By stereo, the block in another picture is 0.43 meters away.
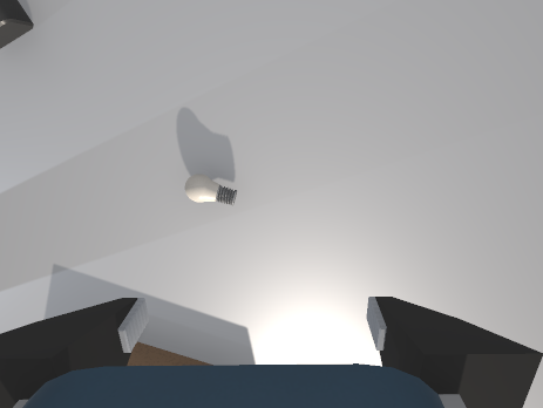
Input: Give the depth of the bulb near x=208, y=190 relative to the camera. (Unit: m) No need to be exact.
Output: The bulb near x=208, y=190 sits about 0.23 meters away.
